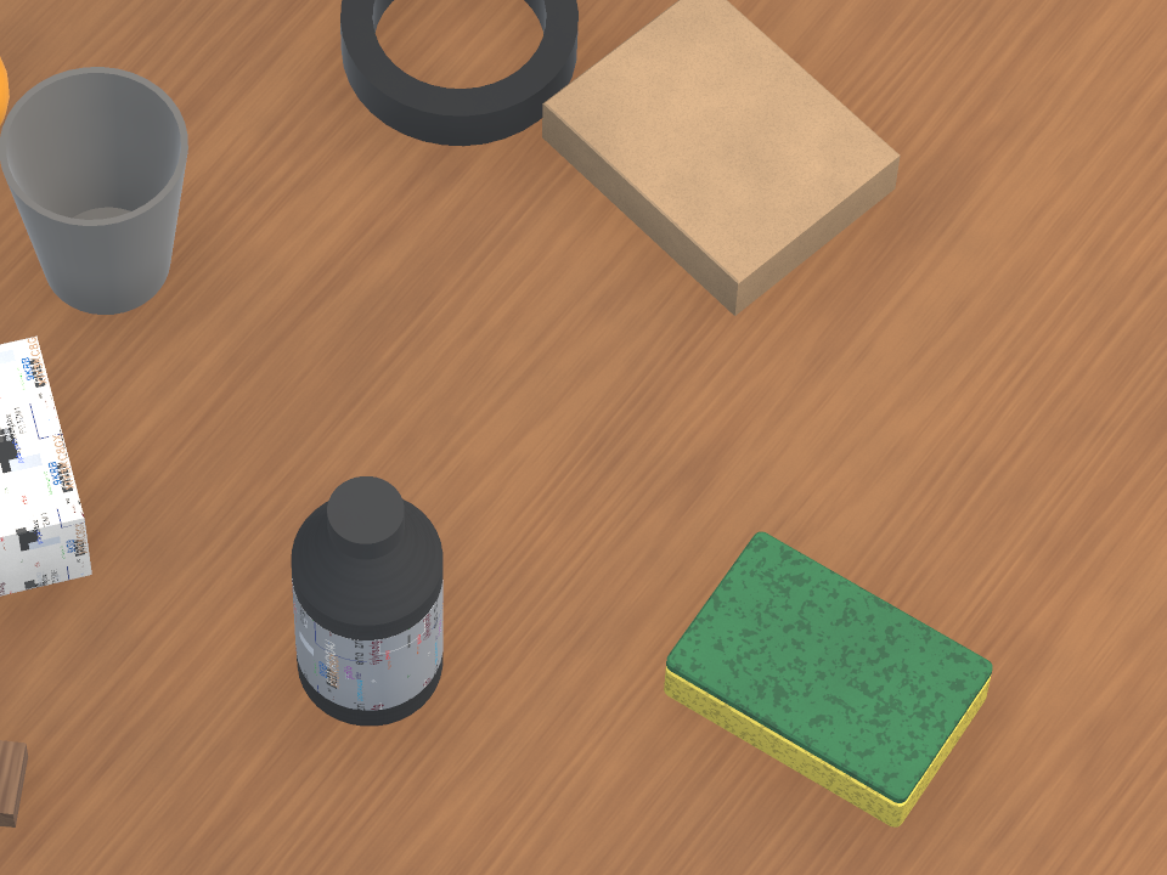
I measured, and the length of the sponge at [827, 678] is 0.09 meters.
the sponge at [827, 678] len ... 0.09 meters
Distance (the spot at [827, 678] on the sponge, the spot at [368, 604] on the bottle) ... 0.15 meters
